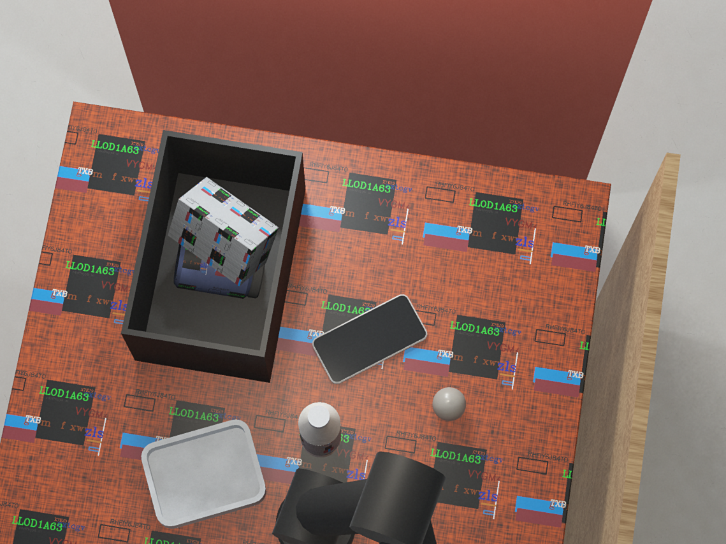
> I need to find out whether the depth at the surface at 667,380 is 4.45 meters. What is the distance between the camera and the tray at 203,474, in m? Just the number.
2.74
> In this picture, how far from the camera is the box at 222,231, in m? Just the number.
2.66
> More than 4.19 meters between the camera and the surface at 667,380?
no
